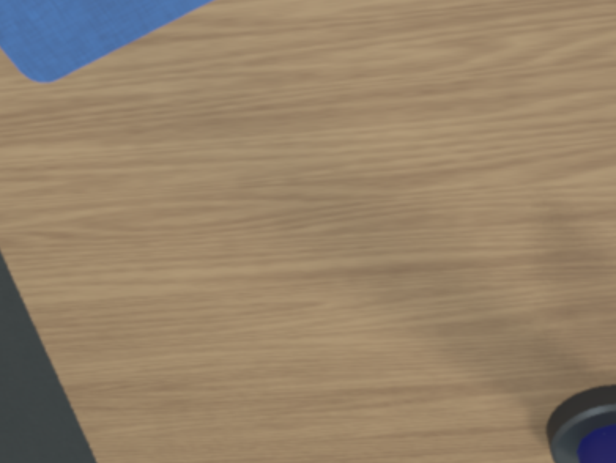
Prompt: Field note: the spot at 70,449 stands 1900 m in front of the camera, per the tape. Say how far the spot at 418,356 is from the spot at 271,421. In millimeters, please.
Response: About 127 mm

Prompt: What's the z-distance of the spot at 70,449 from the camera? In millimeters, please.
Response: About 1935 mm, going by the photo. Is 1900 m a typo?

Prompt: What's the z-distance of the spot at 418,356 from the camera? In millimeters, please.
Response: About 572 mm

